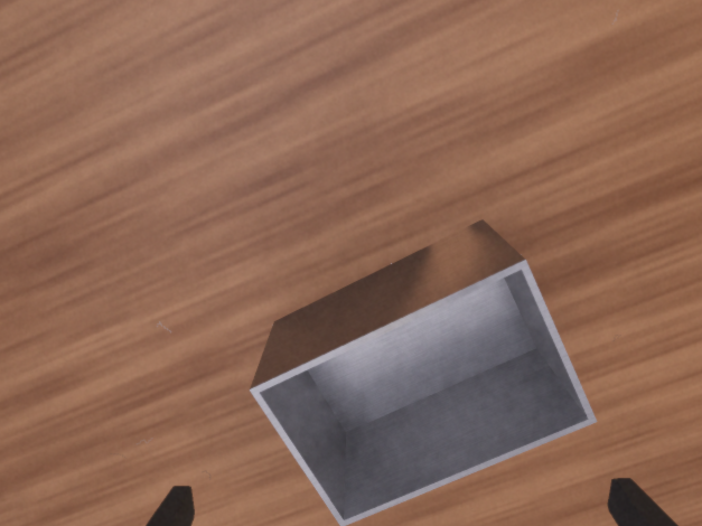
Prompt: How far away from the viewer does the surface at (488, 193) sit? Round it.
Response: 19 centimetres

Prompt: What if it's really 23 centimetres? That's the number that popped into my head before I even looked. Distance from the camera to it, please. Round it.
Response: 19 centimetres

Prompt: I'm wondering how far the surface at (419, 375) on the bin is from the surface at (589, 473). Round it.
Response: 10 centimetres

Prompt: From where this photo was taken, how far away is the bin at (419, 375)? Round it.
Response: 21 centimetres

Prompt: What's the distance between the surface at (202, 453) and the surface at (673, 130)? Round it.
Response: 23 centimetres

